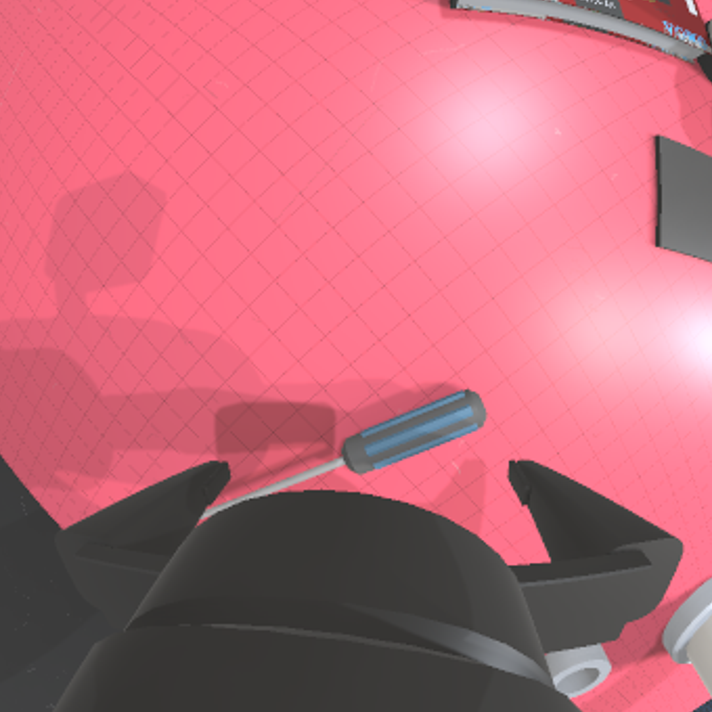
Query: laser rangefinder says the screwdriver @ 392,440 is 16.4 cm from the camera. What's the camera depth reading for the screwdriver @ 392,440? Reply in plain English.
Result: The screwdriver @ 392,440 is at a depth of 16.4 cm.
